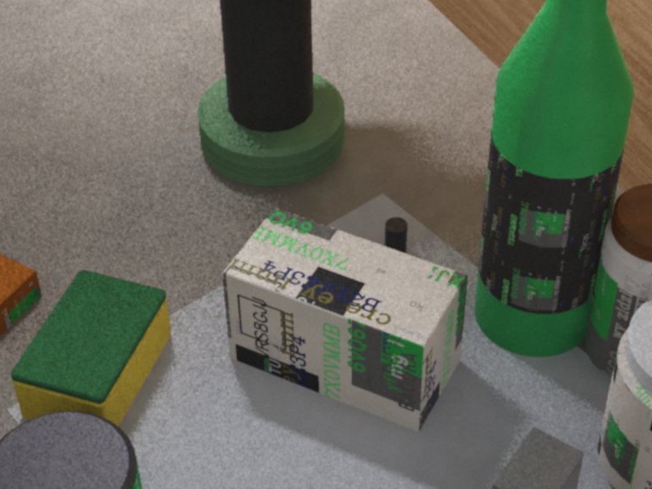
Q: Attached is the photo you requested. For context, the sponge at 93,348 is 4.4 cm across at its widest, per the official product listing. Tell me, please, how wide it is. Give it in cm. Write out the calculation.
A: Actual size ~ 4.4 cm (your figure)
No estimate is needed, so the answer is 4.4 cm.
